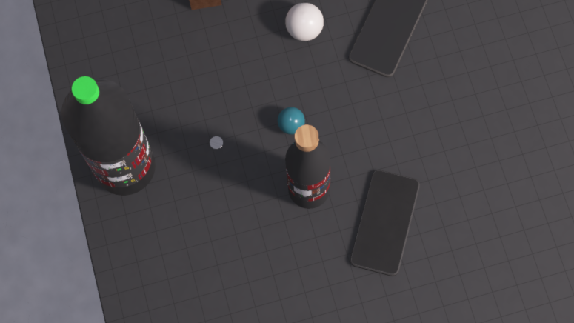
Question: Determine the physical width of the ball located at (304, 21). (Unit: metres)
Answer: 0.06 metres

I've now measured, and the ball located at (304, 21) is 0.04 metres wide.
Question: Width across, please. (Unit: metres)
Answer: 0.04 metres

